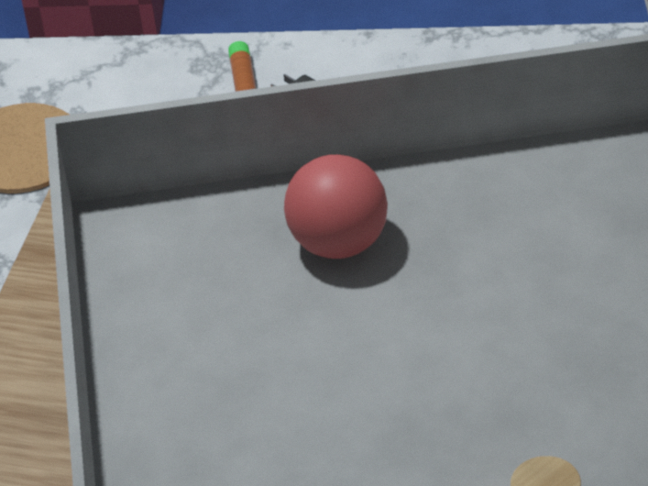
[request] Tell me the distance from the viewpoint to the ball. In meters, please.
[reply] 1.71 m
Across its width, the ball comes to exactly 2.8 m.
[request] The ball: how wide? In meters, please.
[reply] It looks closer to 0.07 m, so I'd double-check that 2.8 m.
